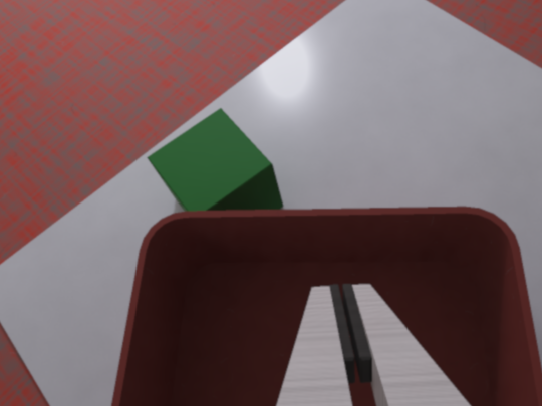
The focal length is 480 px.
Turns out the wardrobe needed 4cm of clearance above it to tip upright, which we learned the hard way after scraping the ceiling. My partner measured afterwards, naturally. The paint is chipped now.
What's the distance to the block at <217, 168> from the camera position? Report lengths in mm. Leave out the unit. 236
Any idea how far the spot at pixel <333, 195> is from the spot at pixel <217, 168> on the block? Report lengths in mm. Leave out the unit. 72
